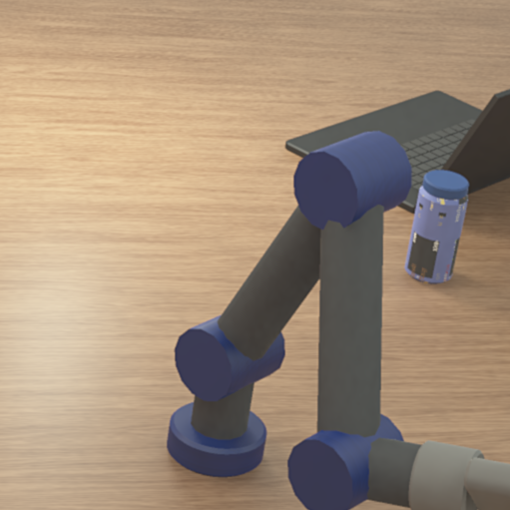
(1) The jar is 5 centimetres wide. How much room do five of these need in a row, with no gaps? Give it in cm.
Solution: 25 cm
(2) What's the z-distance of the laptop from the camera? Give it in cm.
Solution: 237 cm
